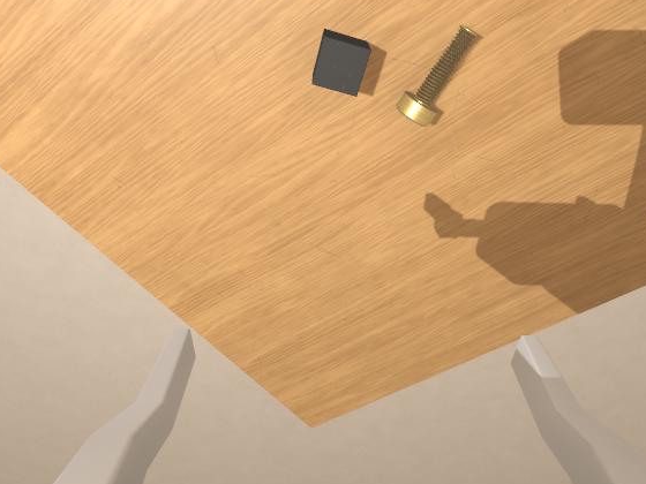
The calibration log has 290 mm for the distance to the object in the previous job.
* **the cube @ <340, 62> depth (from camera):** 301 mm
